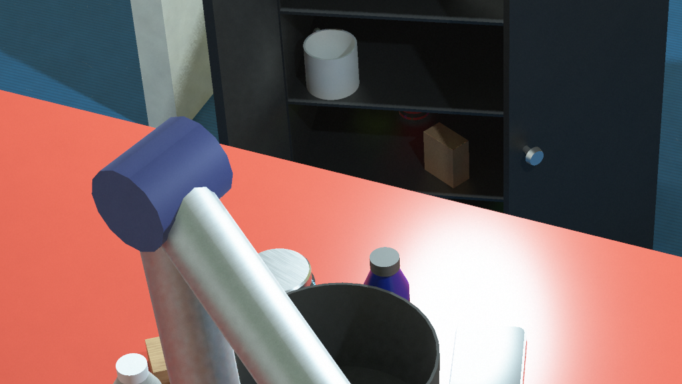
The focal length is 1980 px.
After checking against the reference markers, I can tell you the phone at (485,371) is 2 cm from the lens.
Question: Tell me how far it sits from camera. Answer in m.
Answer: Roughly 2 m. The 2 cm figure must have the wrong number or unit.

